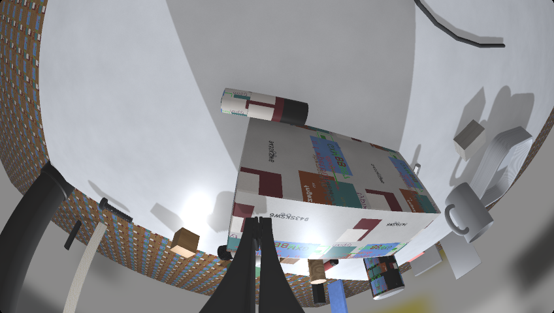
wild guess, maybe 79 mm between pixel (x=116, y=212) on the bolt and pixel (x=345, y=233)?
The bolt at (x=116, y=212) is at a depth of 249 mm.
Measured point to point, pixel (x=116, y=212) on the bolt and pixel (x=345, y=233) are 348 mm apart.
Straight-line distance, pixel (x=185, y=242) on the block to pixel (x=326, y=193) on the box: 265 mm.
